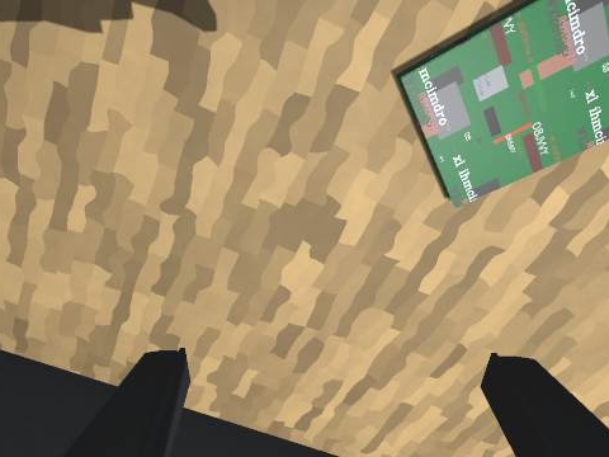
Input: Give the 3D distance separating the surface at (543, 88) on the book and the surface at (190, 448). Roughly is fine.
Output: 59 centimeters
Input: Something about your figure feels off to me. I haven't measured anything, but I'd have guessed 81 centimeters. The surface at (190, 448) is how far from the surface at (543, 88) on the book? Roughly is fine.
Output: 59 centimeters
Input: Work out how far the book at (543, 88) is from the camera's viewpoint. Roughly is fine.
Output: 35 centimeters
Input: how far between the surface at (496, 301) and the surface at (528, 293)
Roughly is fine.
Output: 4 centimeters
